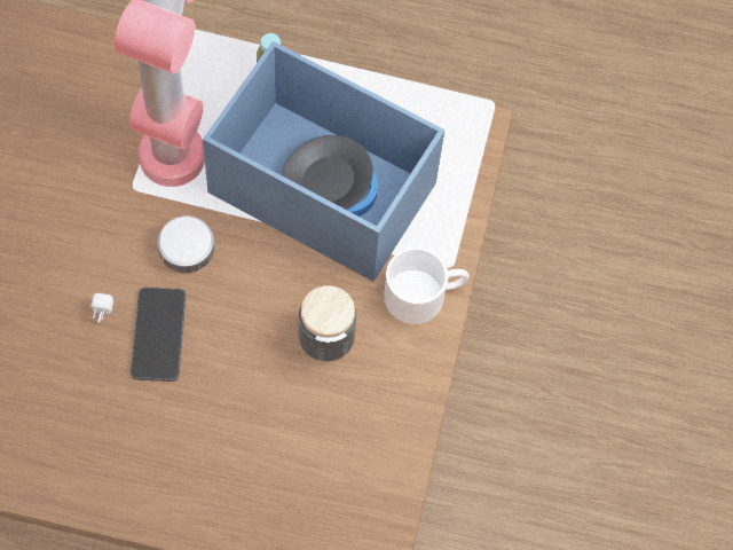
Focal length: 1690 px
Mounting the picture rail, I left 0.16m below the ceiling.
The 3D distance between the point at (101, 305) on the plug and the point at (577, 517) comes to 1m.
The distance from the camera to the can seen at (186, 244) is 2.6m.
